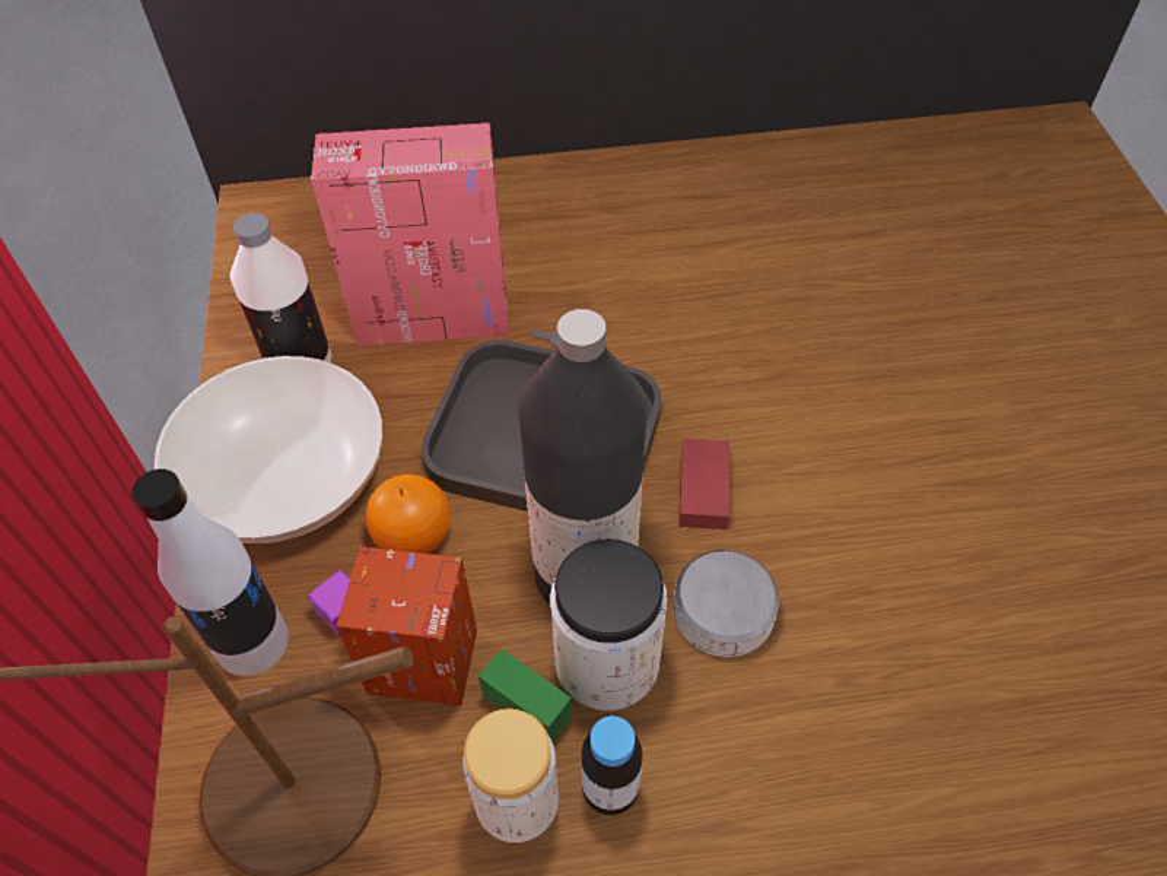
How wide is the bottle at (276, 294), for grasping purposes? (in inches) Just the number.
2.5
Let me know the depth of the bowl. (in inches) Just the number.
37.8
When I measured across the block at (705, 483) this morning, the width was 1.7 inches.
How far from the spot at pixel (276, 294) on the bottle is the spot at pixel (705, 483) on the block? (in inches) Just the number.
16.6
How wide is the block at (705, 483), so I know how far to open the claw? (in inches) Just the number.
1.7
